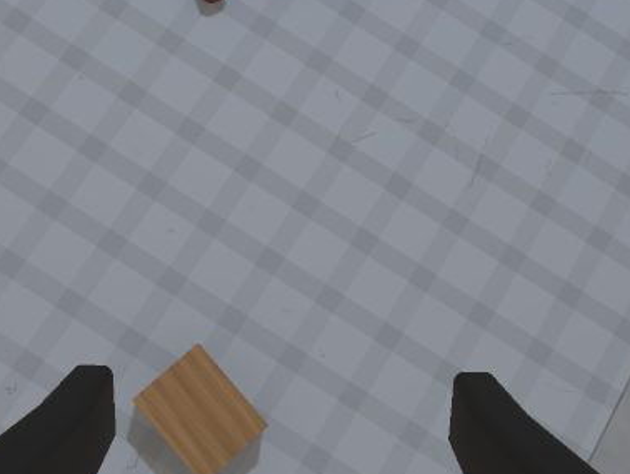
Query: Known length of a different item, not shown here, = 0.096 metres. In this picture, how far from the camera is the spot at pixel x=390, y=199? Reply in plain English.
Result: The depth of the spot at pixel x=390, y=199 is 0.268 metres.
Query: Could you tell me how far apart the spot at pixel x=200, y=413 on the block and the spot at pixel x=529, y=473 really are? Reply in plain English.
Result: The distance from the spot at pixel x=200, y=413 on the block to the spot at pixel x=529, y=473 is 0.137 metres.
